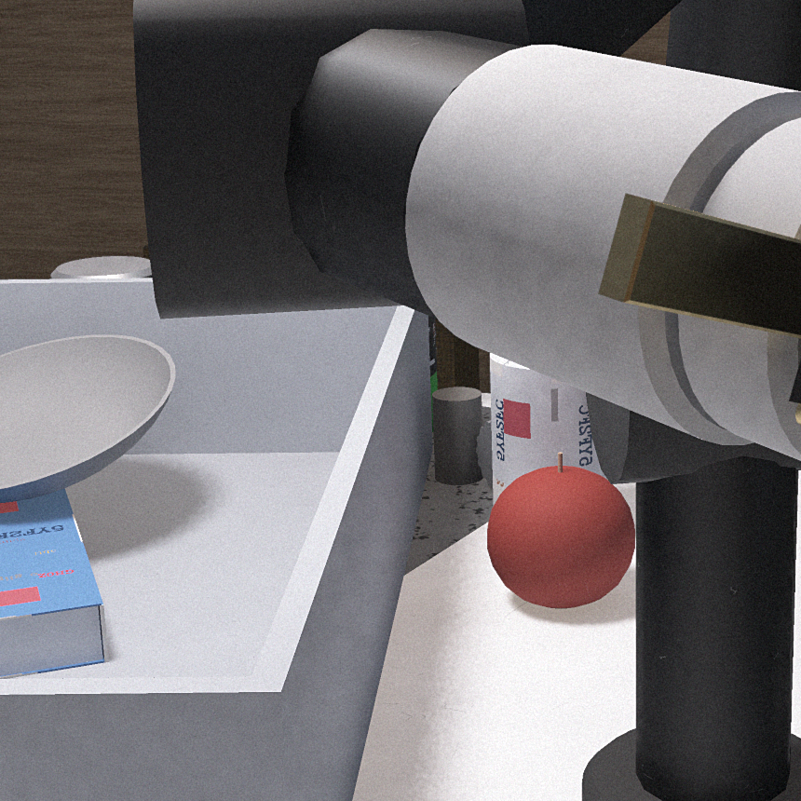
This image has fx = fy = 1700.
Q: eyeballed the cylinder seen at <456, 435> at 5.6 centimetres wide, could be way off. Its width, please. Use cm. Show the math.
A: Distance from the camera ≈ 106.7 cm
Opposite edges: (434, 436), (477, 436)
Size in the image = 477 − 434 = 43 px
Real size = distance from the camera × size in the image / focal length = 106.7 × 43 / 1700 = 2.7 cm
